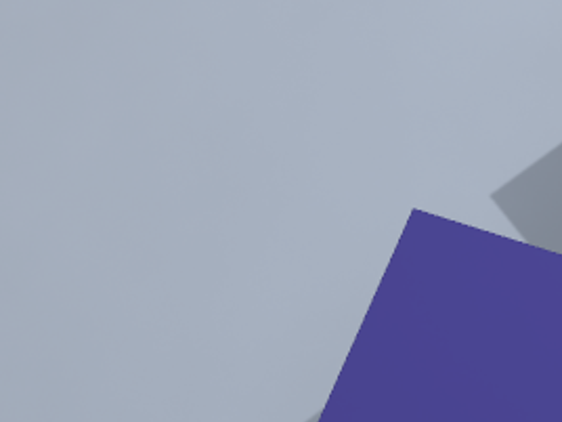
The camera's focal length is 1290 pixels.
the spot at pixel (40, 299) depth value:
29.5 centimeters
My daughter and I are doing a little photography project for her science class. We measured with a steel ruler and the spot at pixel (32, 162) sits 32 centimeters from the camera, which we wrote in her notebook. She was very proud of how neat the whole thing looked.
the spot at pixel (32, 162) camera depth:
32 centimeters
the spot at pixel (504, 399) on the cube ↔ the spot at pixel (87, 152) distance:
14.3 centimeters
